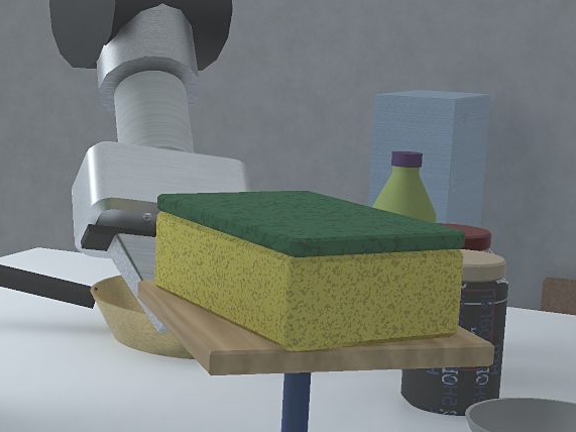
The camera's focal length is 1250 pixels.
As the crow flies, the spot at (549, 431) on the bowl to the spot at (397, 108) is 218.9 cm.
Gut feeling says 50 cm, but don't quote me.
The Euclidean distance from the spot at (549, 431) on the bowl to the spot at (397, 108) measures 218.9 cm.
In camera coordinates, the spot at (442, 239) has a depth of 41.6 cm.
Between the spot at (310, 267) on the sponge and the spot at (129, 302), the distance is 95.1 cm.
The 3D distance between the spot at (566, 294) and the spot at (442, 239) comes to 327.6 cm.
